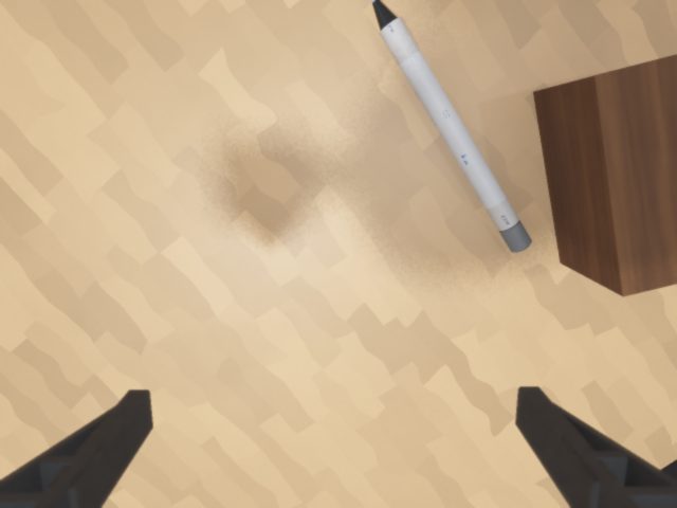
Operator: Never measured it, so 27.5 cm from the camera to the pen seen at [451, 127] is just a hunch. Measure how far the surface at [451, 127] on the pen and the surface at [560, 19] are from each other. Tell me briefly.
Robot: I'd say 6.9 cm.
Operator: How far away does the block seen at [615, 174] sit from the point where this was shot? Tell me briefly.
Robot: Looks like 18 cm.
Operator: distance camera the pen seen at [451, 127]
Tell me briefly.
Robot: Looks like 21.8 cm.
